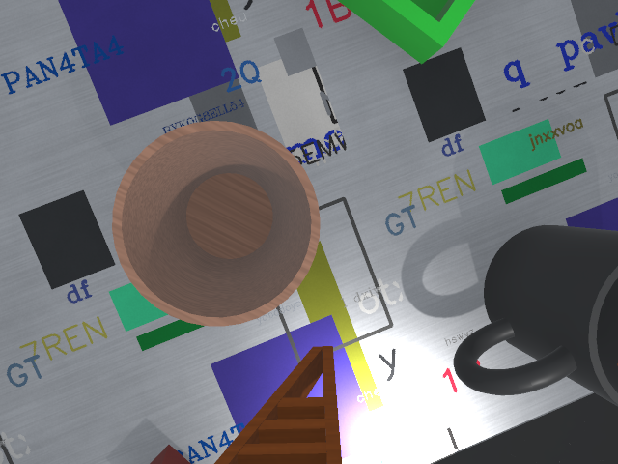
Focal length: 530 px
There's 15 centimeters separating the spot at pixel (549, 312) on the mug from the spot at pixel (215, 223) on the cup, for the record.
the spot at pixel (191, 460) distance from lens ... 26 centimeters
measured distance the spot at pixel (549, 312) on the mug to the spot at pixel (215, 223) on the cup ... 15 centimeters
